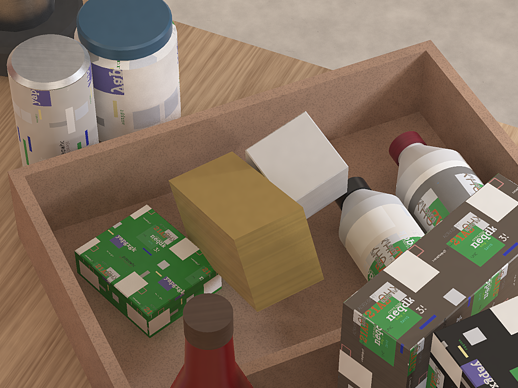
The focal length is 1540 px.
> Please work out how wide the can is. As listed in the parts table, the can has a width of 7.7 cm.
7.7 cm
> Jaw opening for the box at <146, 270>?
around 9.4 cm
